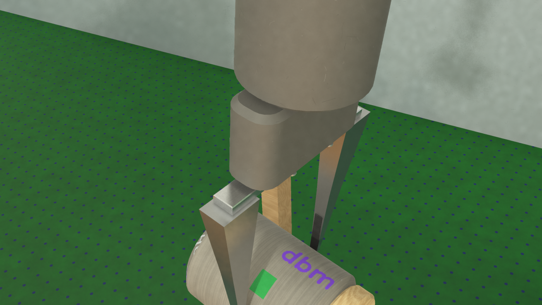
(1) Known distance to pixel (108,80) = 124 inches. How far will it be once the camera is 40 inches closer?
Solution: 84 inches
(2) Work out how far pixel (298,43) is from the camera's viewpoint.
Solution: About 11 inches
